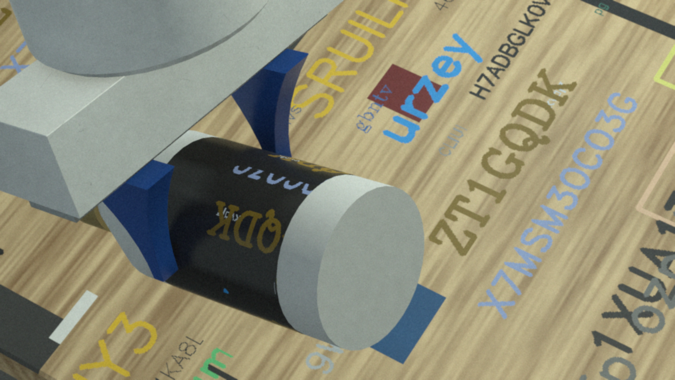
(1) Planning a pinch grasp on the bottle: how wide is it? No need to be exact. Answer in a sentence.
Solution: The width across the bottle works out to 0.05m.
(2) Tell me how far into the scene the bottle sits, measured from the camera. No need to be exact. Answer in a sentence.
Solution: The bottle sits 0.43m from the camera.
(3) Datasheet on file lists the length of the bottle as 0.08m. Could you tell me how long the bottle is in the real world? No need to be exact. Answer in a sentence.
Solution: Along its longest axis, the bottle measures 0.08m.
